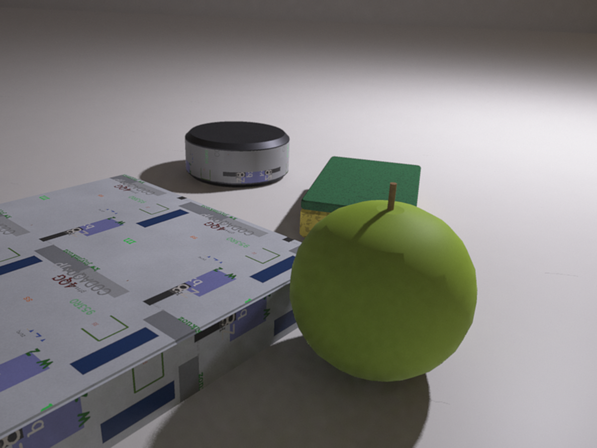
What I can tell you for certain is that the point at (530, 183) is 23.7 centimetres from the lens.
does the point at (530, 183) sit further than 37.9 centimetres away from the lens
No.
